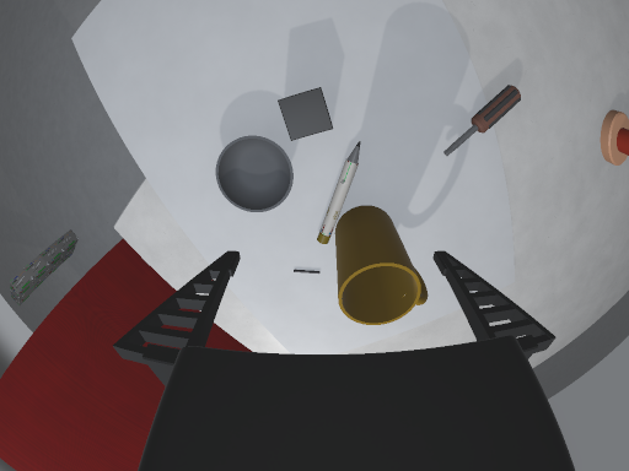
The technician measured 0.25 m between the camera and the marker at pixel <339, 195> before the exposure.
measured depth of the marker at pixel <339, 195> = 0.25 m
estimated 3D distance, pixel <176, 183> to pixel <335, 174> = 0.17 m
